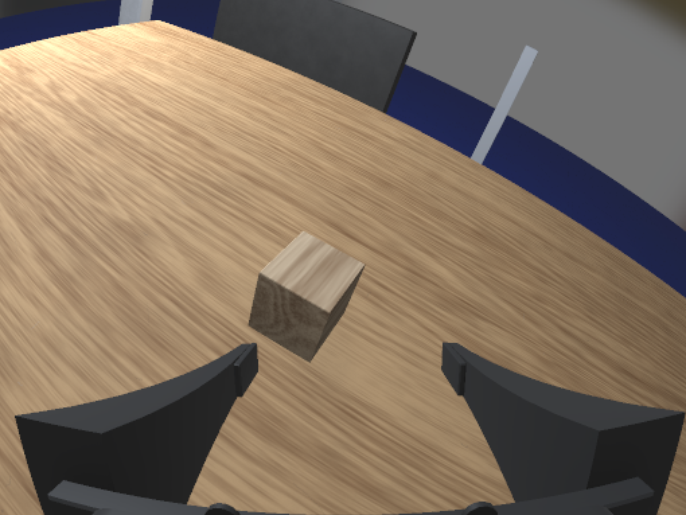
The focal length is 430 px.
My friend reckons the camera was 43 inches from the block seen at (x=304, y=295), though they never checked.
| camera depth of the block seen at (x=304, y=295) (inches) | 10.3 |
